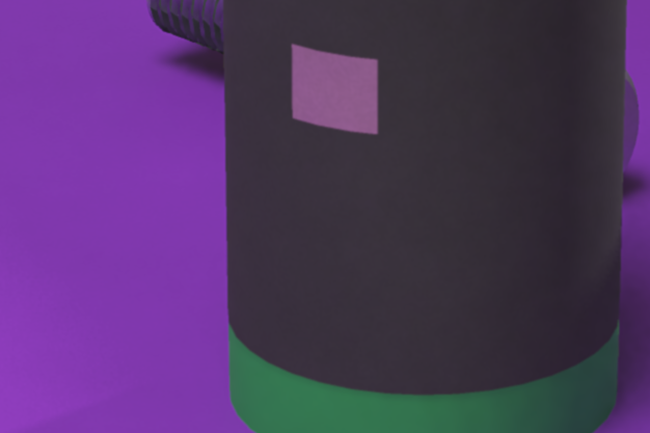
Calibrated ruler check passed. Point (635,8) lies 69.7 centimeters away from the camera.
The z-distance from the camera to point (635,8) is 69.7 centimeters.
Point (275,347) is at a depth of 55.2 centimeters.
